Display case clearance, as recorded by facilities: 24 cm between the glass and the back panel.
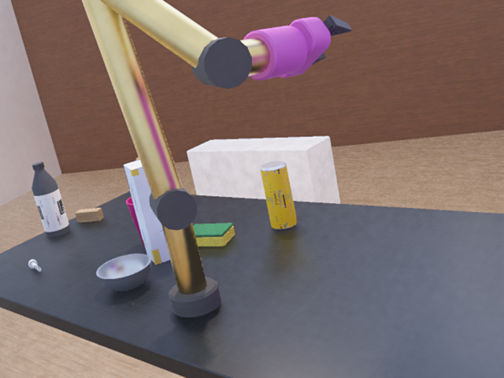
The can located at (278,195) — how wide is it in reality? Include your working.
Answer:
Depth ≈ 117.2 cm
Edge pixels: (265, 198), (292, 193)
Size in the image = √((292 − 265)² + (198 − 193)²) = 27 px
Focal length ≈ 590 px
Actual size = depth × size in the image / focal length = 117.2 × 27 / 590 = 5.4 cm
